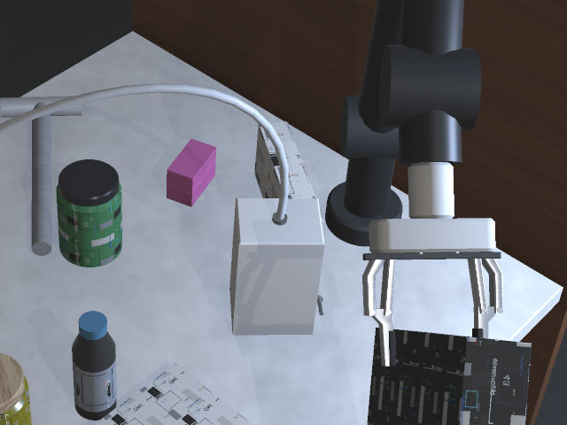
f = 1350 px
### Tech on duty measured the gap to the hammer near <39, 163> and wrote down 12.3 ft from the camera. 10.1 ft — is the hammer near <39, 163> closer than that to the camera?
no

